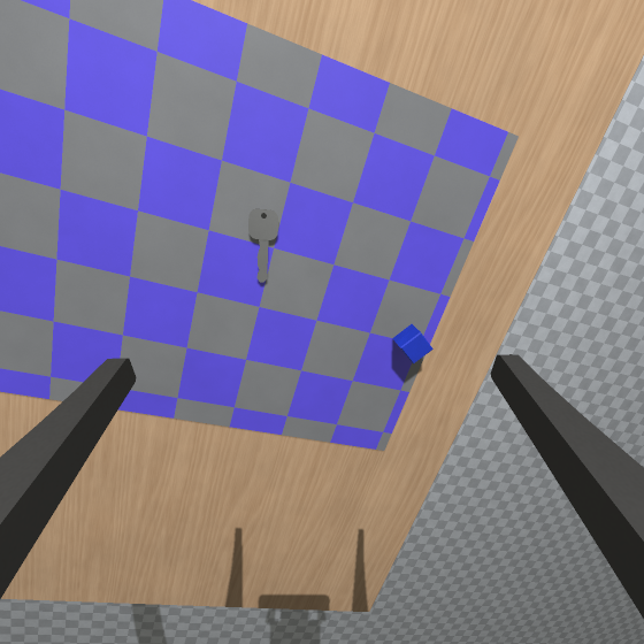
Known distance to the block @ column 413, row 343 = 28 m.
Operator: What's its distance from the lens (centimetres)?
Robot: Roughly 28.2 cm. The 28 m figure must have the wrong number or unit.
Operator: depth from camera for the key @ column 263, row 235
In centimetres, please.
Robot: 25.3 cm.
